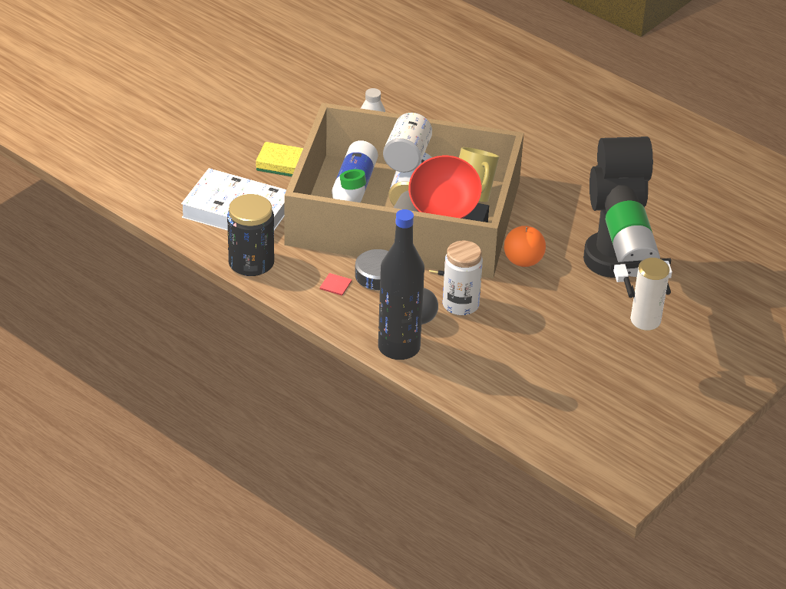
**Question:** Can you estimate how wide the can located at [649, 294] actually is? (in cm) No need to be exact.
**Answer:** Approximately 5 cm.

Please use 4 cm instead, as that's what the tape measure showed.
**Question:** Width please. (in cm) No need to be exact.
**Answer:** 4 cm.

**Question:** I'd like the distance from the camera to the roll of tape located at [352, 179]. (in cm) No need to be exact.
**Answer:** Approximately 316 cm.

